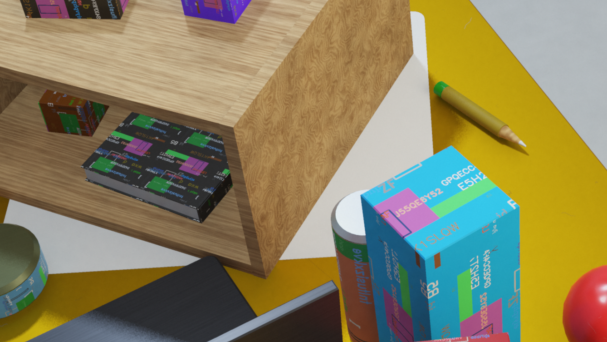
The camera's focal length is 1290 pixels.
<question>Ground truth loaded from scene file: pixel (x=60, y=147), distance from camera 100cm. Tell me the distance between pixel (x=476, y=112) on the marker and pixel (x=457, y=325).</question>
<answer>28.5cm</answer>
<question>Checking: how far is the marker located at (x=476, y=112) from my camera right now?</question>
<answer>97.1cm</answer>
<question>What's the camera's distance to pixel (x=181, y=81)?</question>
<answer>82.9cm</answer>
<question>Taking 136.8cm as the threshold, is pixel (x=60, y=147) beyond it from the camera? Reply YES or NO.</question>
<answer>NO</answer>
